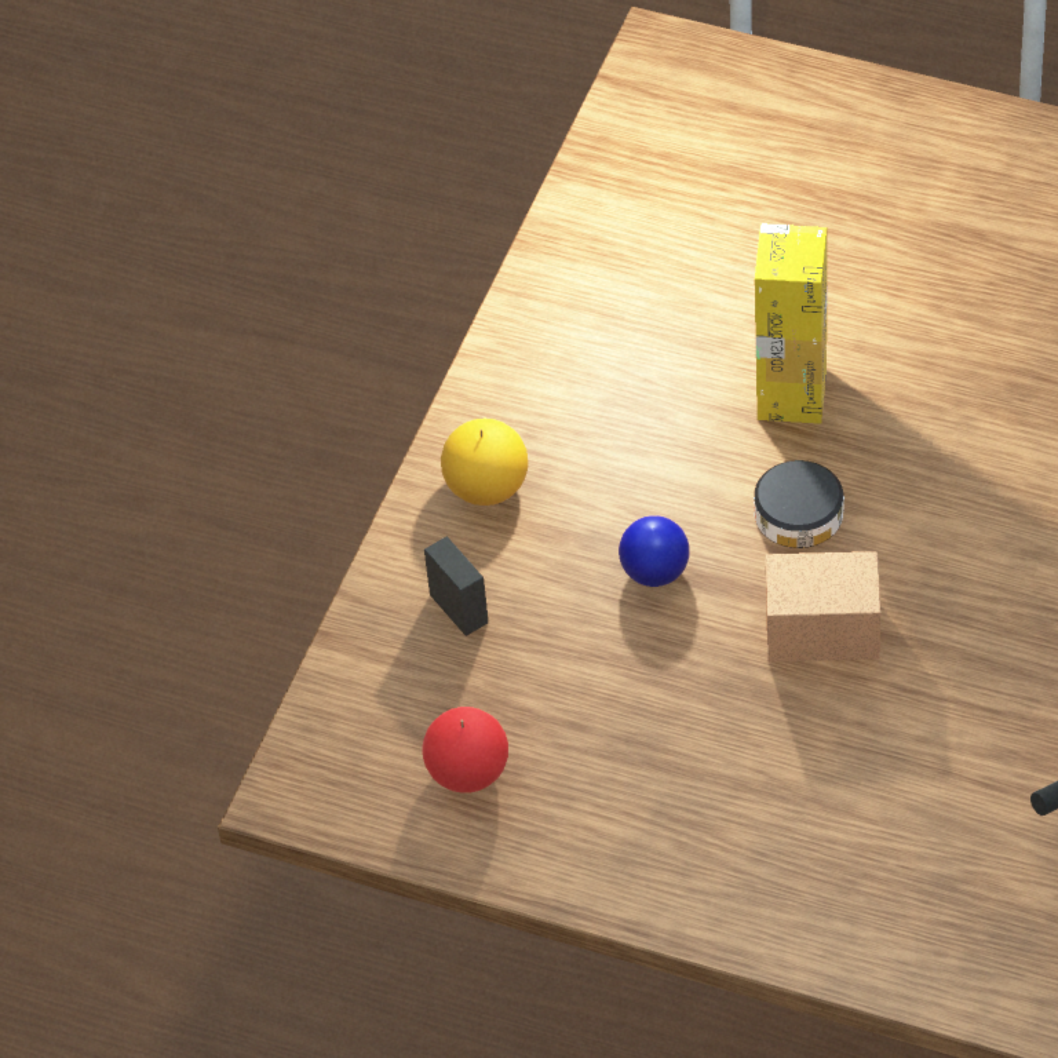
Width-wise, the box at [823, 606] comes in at 0.3 ft.
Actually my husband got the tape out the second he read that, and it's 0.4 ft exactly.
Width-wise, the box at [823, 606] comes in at 0.4 ft.
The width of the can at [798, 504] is 0.3 ft.
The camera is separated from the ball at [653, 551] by 14.5 ft.
